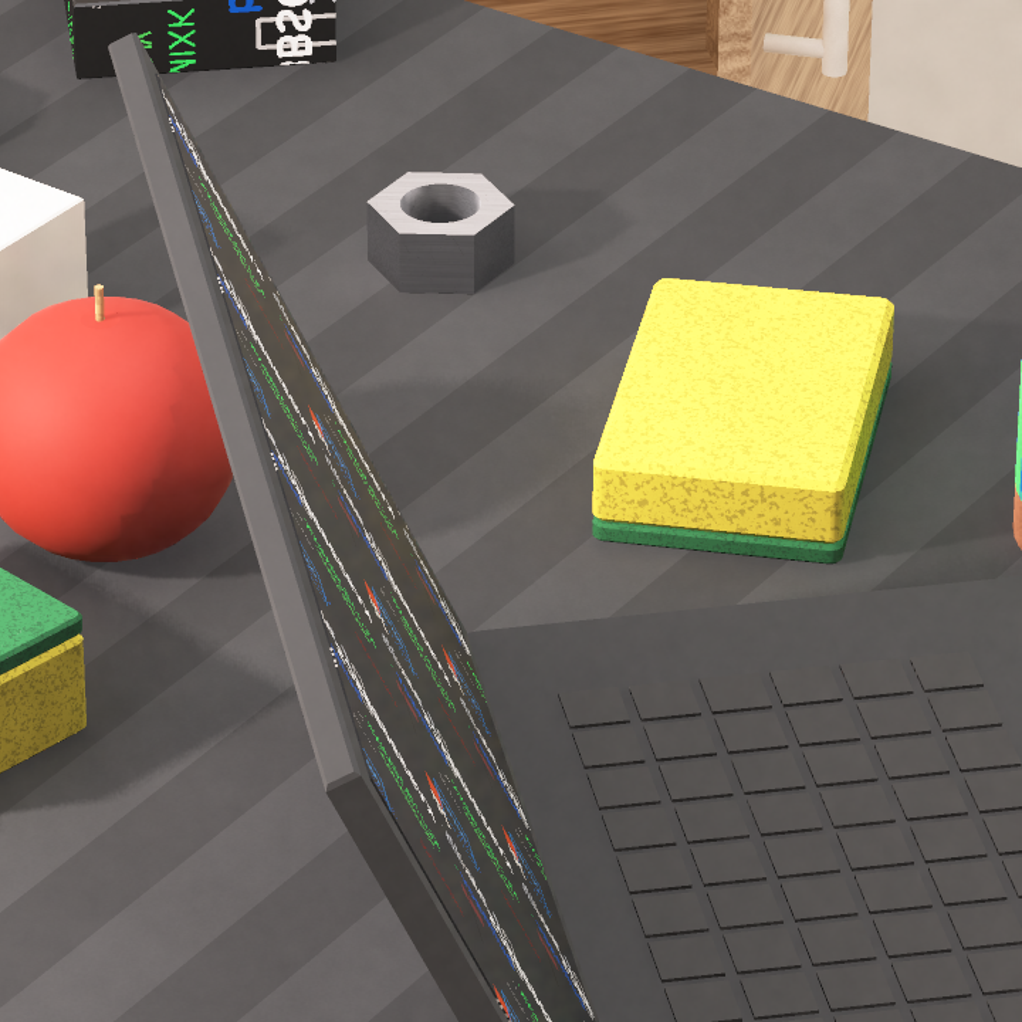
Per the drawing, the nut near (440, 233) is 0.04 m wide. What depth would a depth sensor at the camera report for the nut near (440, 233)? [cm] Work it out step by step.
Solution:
Real size ≈ 4.0 cm (from the question)
Edge pixels: (368, 232), (513, 232)
Size in the image = 513 - 368 = 145 px
Focal length ≈ 5930 px
Depth = focal length × real size / size in the image = 5930 × 4.0 / 145 = 163.6 cm
